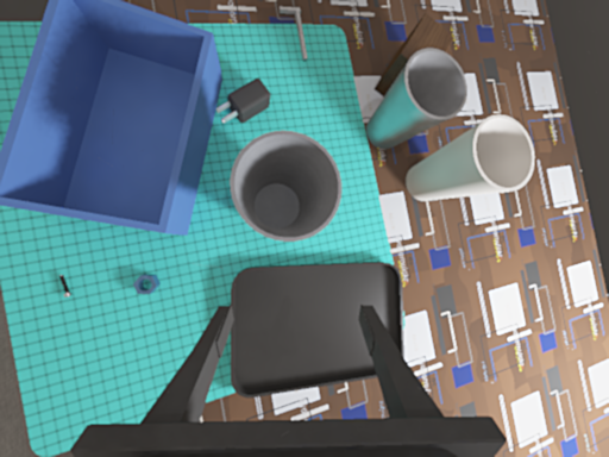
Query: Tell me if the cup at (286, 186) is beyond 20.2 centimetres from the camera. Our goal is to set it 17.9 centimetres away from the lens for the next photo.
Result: yep
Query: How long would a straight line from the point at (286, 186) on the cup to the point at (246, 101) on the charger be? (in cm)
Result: 10.2 centimetres or so.
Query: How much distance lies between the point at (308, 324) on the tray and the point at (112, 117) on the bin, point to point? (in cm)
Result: About 32.2 centimetres.
